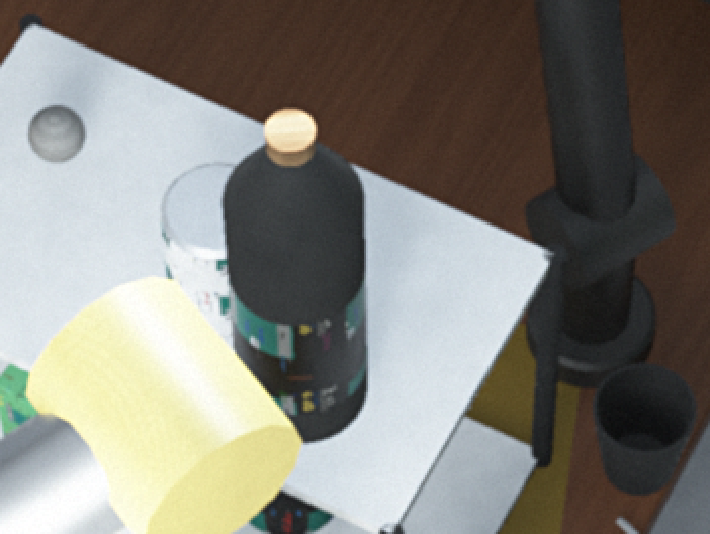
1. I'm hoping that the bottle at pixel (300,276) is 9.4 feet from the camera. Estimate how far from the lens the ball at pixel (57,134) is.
Approx. 8.3 feet
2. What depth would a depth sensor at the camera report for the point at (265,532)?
Approx. 8.9 feet
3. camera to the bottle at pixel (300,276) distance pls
Approx. 7.4 feet
